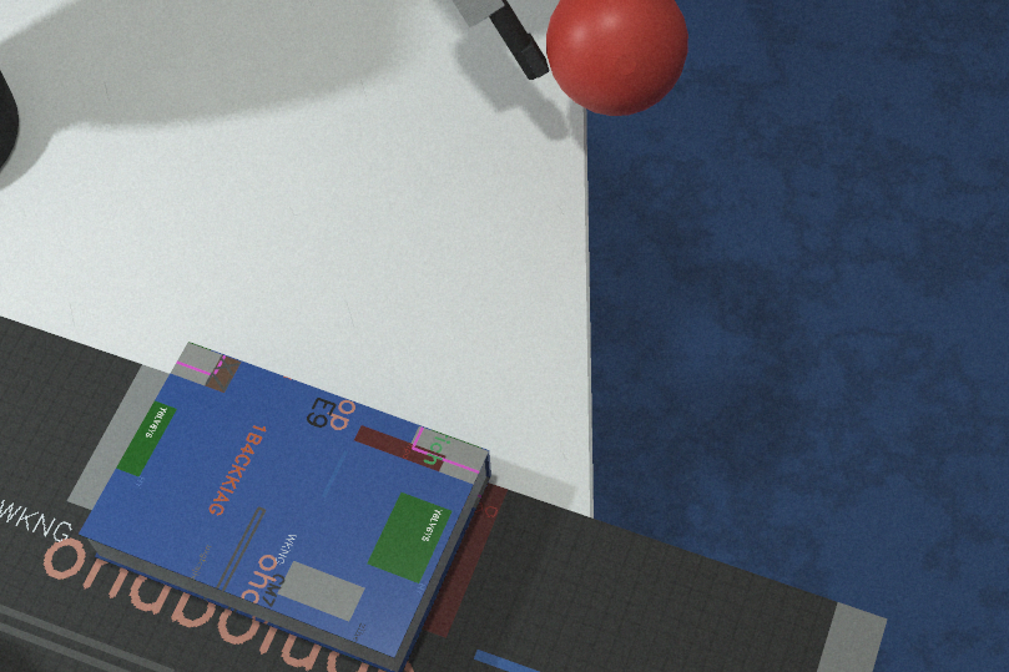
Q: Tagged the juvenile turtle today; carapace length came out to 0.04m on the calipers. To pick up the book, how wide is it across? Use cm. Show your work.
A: Depth ~ 80.0 cm
Opposite edges: (242, 613), (328, 393)
Apparent span = sqrt((328 - 242)**2 + (613 - 393)**2) = 236 px
Focal length ~ 1560 px
Actual span = depth * apparent span / focal length = 80.0 * 236 / 1560 = 12.1 cm
